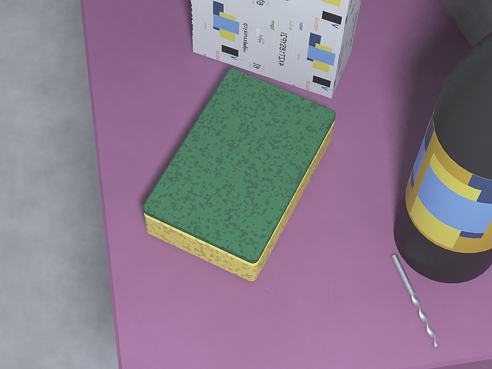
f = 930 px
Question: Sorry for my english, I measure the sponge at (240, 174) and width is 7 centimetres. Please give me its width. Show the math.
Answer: Actual size: about 7.0 cm, as given
There's nothing to calculate: the width is 7.0 cm.
